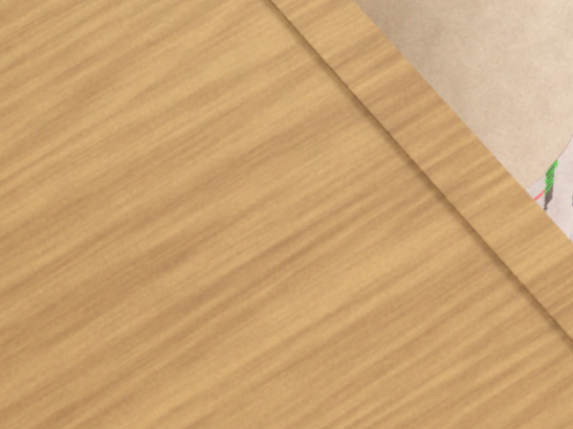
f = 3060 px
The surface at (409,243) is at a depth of 38.9cm.
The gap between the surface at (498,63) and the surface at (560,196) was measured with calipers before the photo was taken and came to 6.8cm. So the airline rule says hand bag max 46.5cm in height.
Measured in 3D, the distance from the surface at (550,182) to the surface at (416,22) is 8.1cm.
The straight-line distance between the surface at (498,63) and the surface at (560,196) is 6.8cm.
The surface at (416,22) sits 51.3cm from the camera.
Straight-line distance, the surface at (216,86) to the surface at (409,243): 3.5cm.
